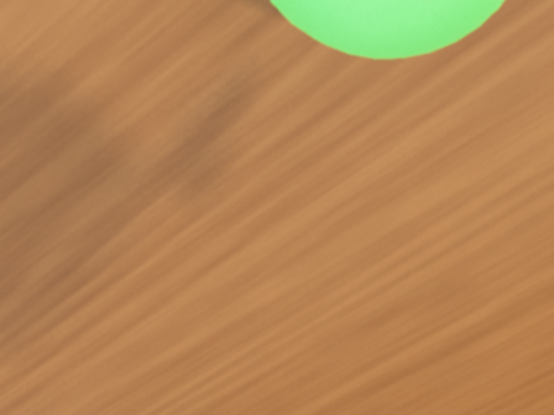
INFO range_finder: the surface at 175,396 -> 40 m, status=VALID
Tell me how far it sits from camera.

40 m can't be right. It looks like about 39.9 cm.

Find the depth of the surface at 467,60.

around 29.5 cm

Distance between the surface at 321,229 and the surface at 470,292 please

around 6.4 cm

